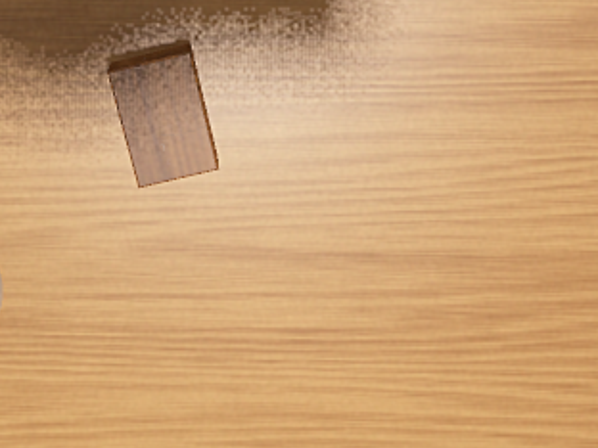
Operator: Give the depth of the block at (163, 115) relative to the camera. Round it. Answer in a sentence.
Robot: In camera coordinates, the block at (163, 115) has a depth of 14 inches.
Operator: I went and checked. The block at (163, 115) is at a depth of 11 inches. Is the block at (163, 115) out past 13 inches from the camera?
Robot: nope
